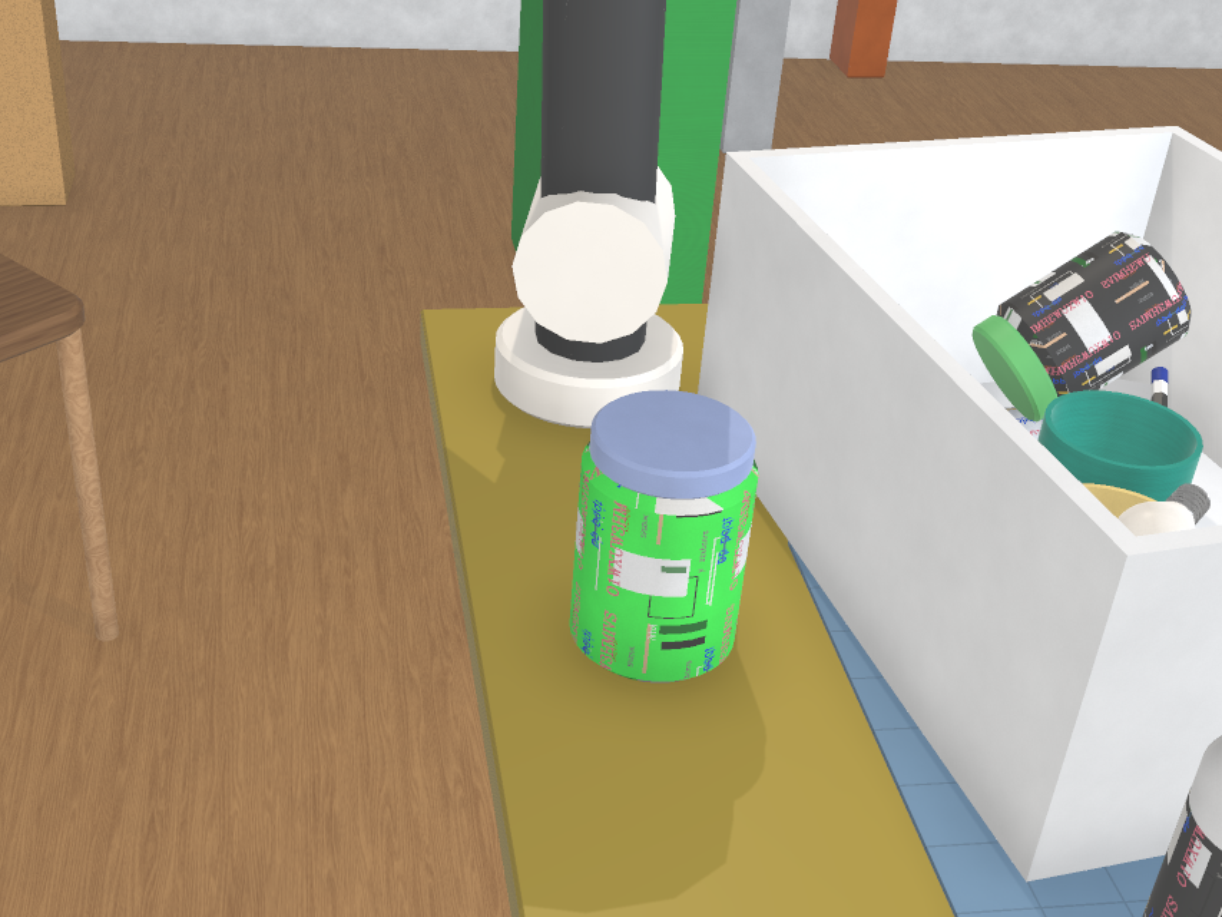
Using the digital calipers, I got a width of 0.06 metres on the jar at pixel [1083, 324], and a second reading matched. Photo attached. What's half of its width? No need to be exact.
0.03 metres

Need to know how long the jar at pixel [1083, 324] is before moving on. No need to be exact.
0.09 metres

